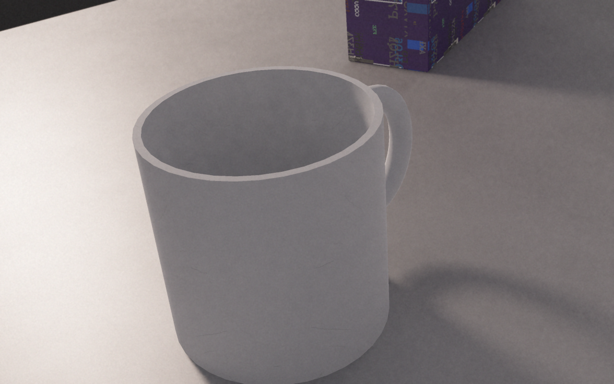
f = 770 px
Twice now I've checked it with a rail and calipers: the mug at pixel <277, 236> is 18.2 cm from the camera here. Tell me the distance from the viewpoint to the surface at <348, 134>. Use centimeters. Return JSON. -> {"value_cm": 22.5}
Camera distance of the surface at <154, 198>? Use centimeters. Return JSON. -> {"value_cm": 19.2}
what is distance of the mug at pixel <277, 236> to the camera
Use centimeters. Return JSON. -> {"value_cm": 18.2}
